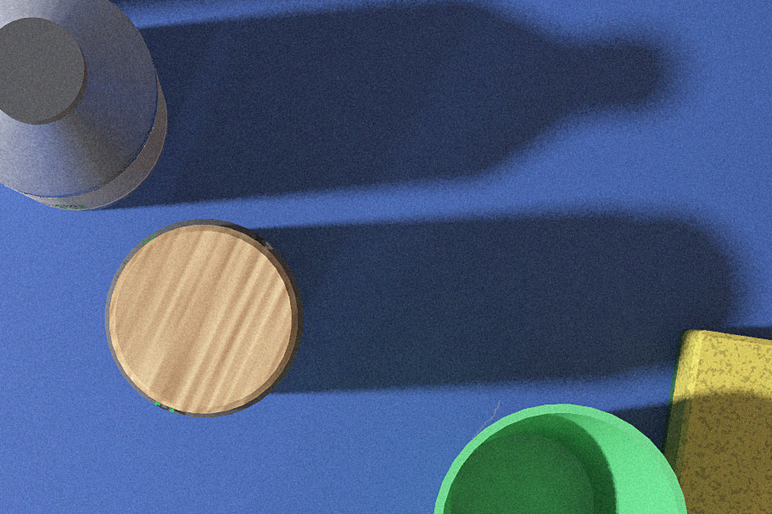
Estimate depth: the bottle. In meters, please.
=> That's 0.562 m.
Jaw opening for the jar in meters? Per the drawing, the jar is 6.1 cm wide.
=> The answer is 0.061 m.
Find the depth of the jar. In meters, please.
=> The depth is 0.597 m.
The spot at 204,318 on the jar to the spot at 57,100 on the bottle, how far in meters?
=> It comes to 0.083 m.
